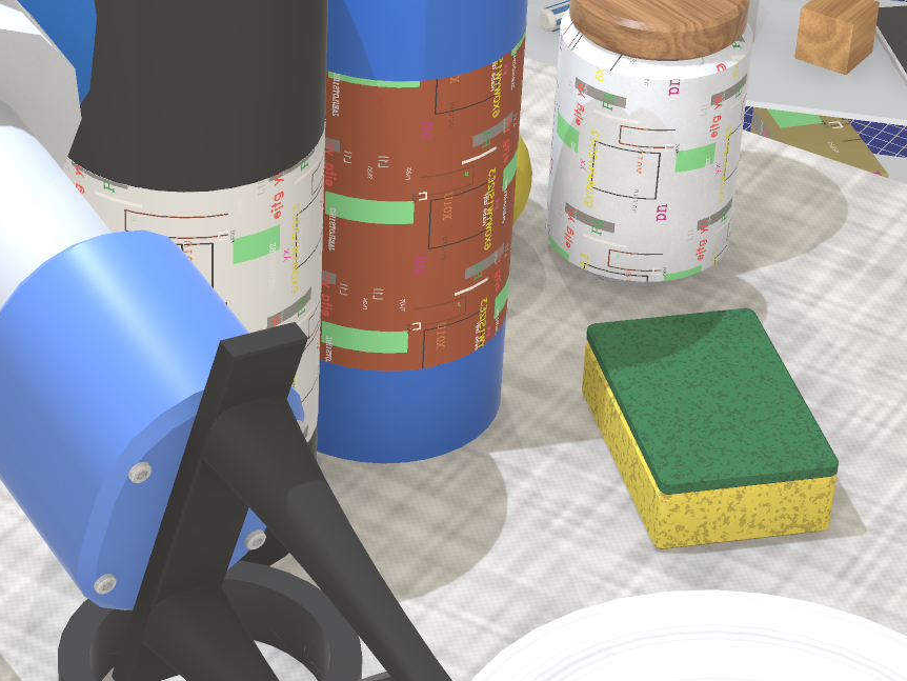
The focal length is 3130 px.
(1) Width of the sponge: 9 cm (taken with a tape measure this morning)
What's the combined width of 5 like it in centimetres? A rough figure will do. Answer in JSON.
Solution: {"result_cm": 45}
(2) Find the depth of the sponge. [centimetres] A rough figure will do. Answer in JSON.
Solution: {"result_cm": 131}
